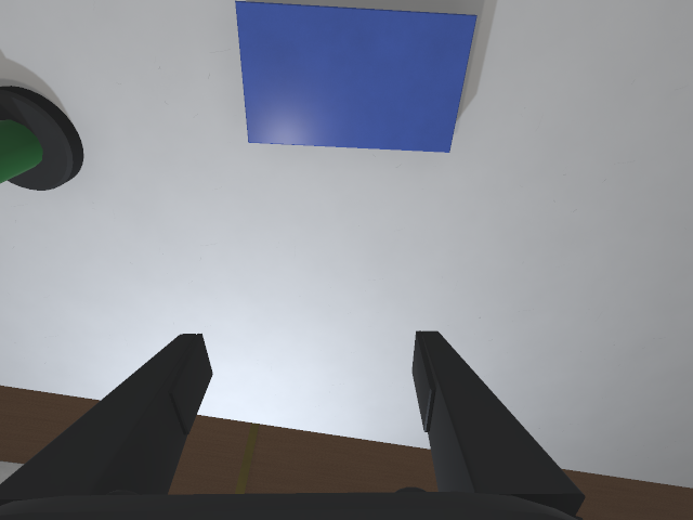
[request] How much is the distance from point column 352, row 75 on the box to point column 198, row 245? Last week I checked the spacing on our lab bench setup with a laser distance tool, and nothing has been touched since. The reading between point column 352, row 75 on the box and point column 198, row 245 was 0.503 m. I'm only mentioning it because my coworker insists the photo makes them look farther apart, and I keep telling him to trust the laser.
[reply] 0.503 m.
